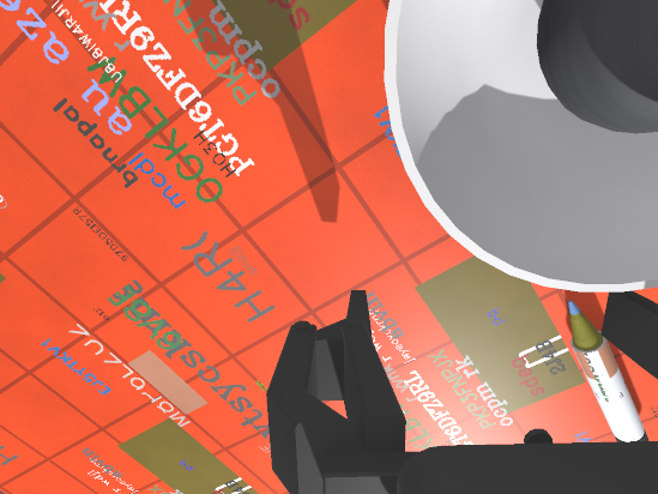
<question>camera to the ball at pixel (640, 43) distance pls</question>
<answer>8.1 cm</answer>
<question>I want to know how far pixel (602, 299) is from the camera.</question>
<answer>16.6 cm</answer>
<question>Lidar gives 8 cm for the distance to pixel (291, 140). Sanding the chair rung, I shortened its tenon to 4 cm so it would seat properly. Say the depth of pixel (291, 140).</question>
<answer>8 cm</answer>
